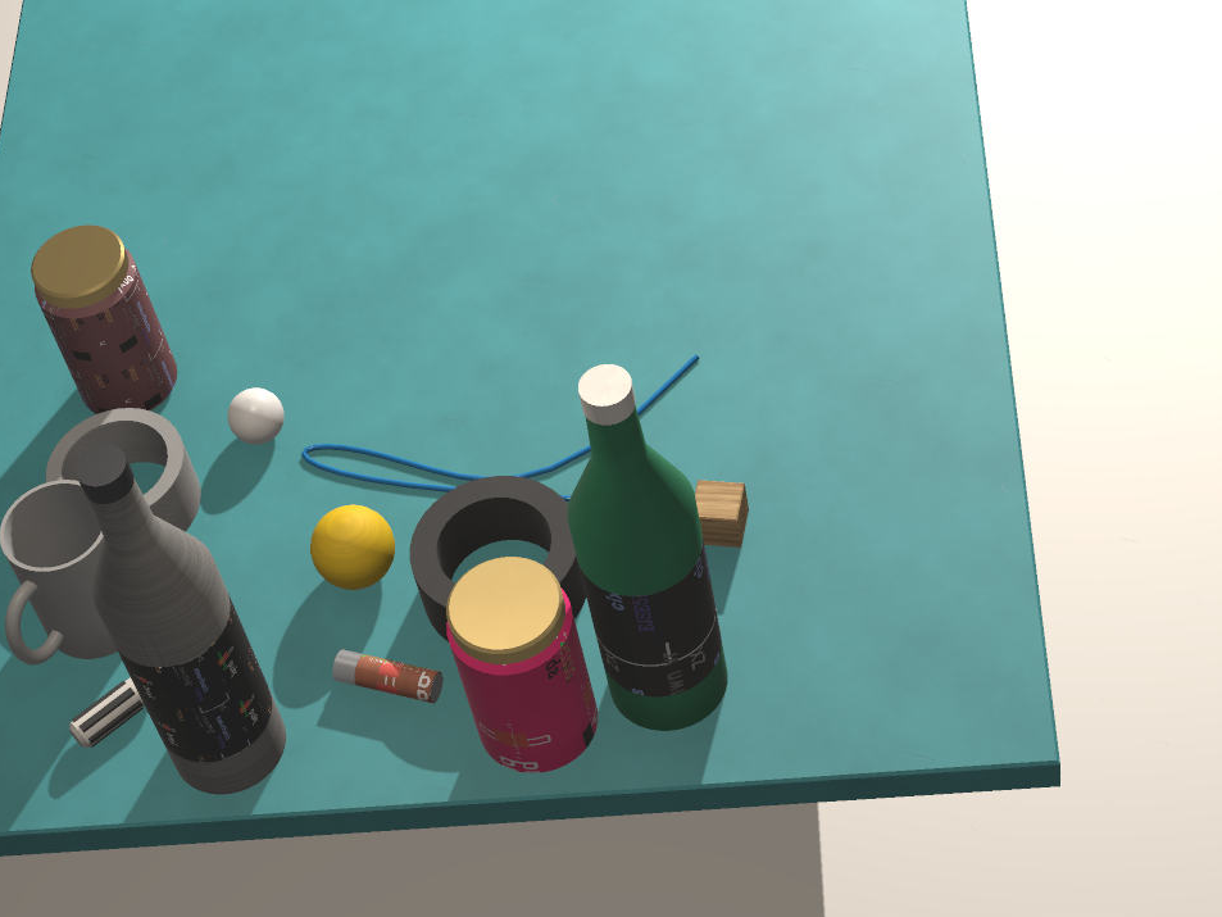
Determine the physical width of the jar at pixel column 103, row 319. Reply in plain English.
I'd put it at 0.07 metres.
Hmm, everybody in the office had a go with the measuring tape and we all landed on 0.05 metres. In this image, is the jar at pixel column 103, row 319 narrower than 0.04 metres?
no
